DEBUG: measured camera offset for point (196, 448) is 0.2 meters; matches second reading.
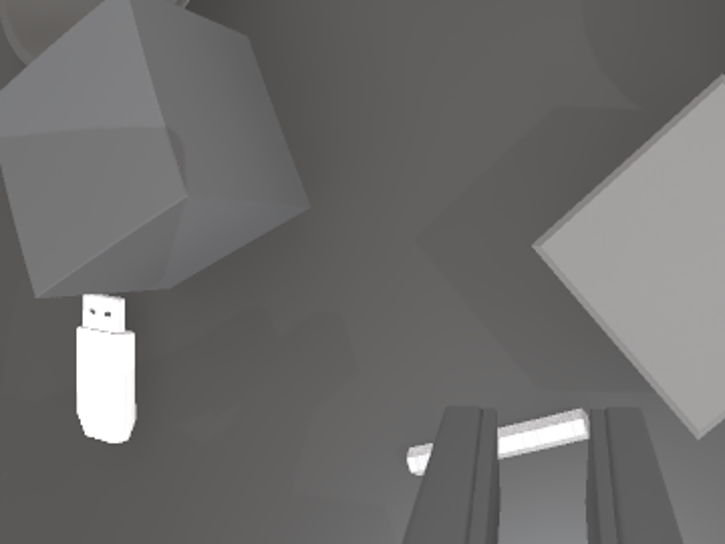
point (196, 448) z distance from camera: 0.2 meters
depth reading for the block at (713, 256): 0.107 meters
